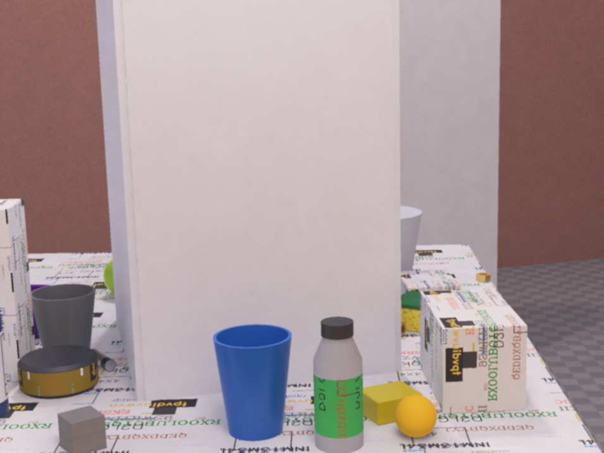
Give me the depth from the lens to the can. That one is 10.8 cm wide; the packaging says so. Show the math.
Real size = 10.8 cm (your figure)
Opposite edges: (18, 375), (98, 368)
Apparent size = sqrt((98 - 18)**2 + (375 - 368)**2) = 80 px
Focal length ~ 1030 px
Distance from the camera = focal length * real size / apparent size = 1030 * 10.8 / 80 = 139.1 cm
